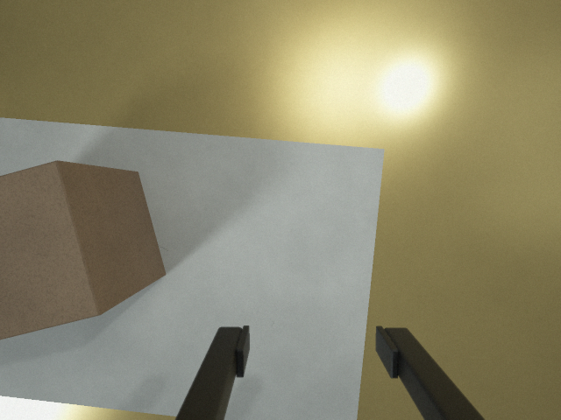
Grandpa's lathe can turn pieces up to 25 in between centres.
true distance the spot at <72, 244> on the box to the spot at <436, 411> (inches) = 7.2
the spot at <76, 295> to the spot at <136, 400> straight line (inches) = 6
